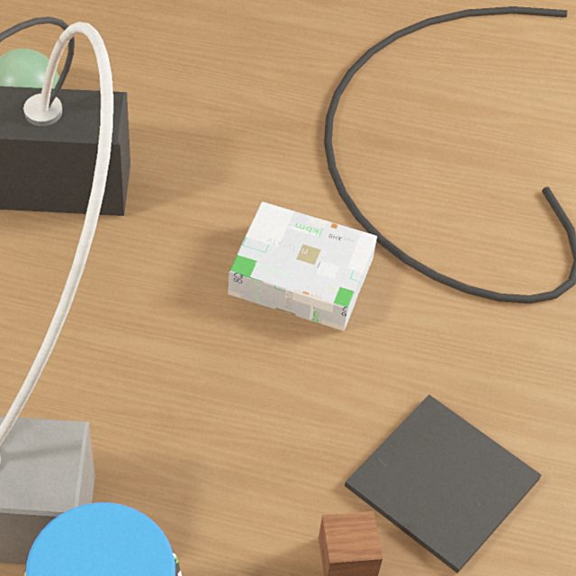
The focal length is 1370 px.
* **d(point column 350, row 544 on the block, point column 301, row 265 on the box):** 215 mm
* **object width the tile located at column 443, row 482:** 89 mm
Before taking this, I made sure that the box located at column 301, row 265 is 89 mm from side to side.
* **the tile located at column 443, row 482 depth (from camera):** 879 mm
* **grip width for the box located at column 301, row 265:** 89 mm
